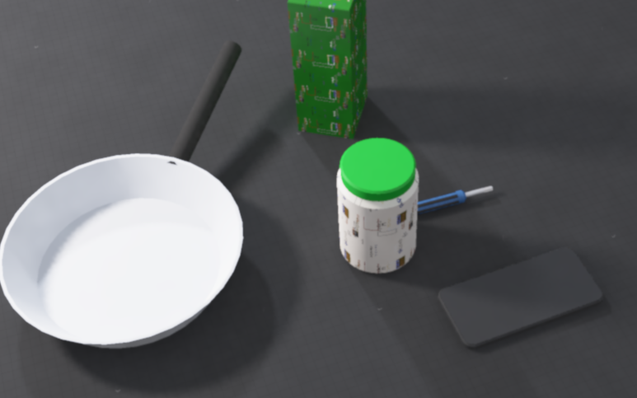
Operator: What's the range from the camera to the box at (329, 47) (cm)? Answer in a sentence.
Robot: In camera coordinates, the box at (329, 47) has a depth of 105.8 centimeters.
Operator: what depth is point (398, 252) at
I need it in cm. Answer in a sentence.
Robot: The range from the camera to point (398, 252) is 100.2 centimeters.
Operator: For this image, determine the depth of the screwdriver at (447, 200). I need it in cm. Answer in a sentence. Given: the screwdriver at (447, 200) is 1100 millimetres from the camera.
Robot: The screwdriver at (447, 200) has a depth from the camera of 110 centimeters.
